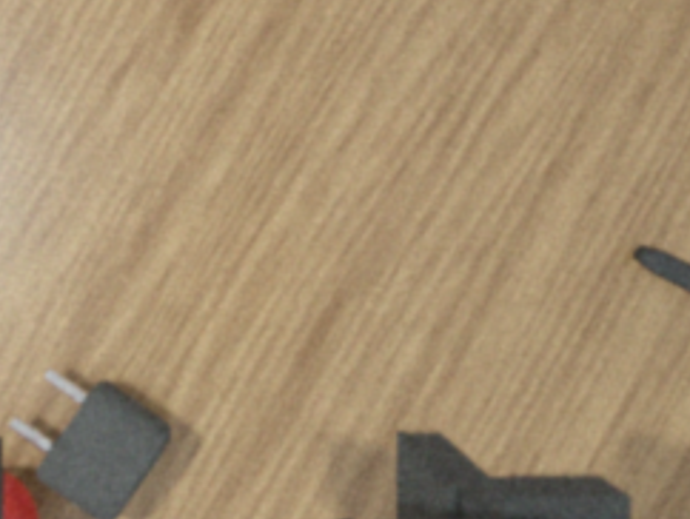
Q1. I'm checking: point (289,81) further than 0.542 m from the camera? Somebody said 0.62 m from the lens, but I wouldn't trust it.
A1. no

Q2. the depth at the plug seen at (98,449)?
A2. ~0.223 m

